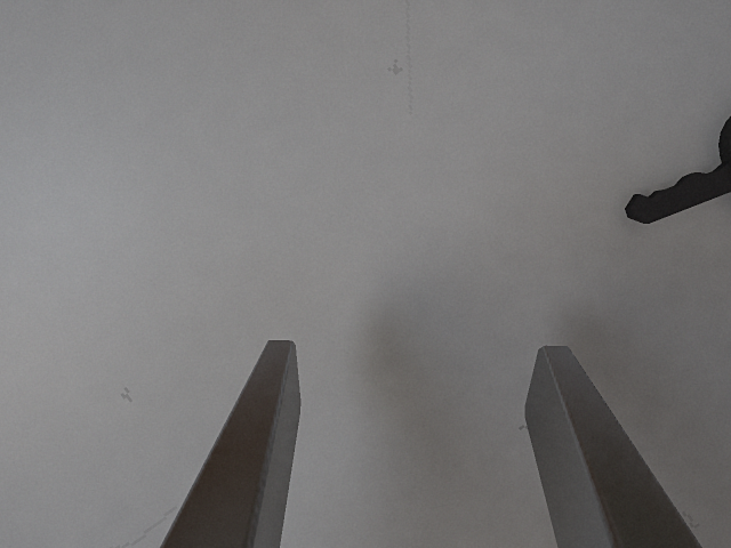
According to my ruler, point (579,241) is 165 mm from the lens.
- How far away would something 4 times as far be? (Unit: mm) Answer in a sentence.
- That comes to 660 mm.
